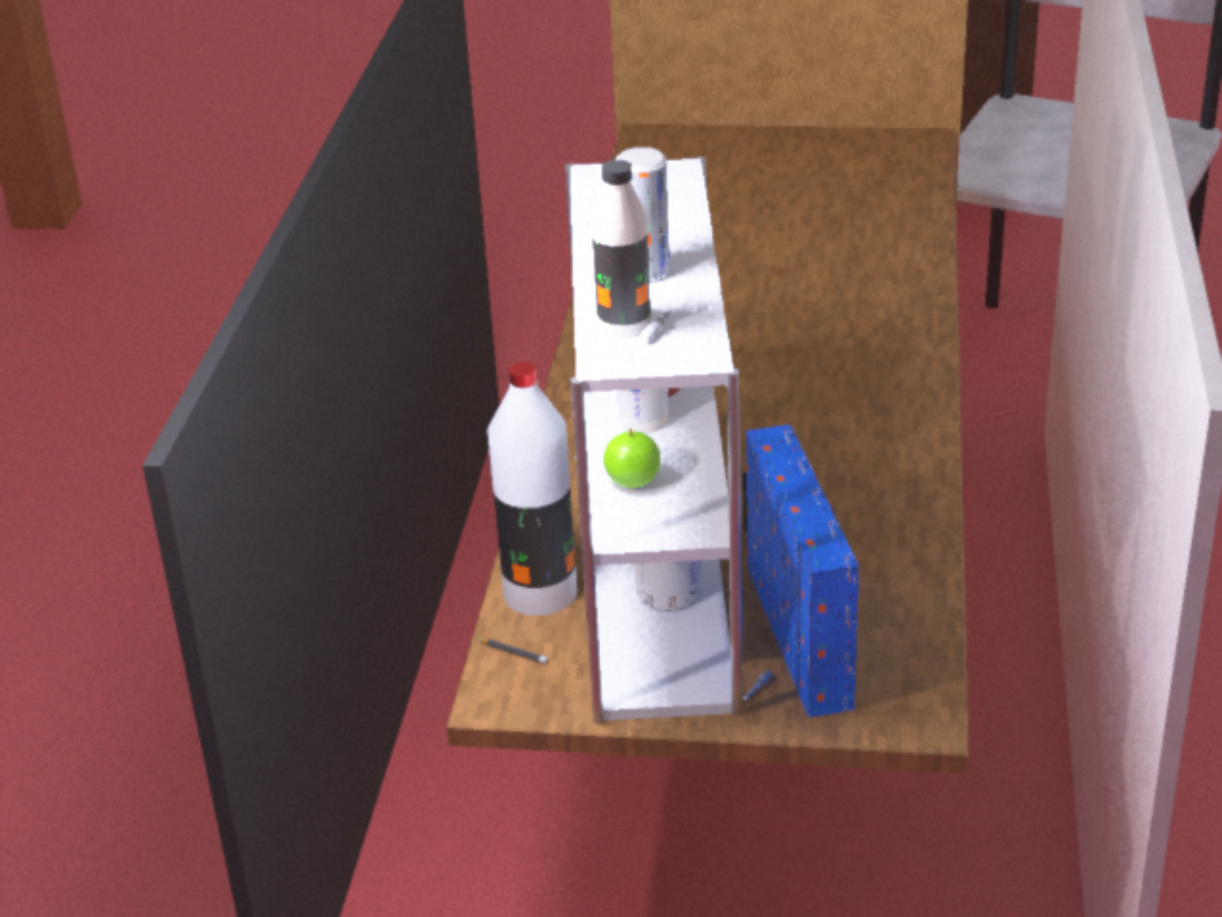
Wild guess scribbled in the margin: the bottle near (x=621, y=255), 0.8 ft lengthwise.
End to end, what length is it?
about 0.6 ft

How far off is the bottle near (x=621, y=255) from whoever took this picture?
about 6.5 ft

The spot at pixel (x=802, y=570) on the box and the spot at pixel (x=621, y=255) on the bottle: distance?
about 1.3 ft

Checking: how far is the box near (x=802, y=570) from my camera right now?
about 7 ft

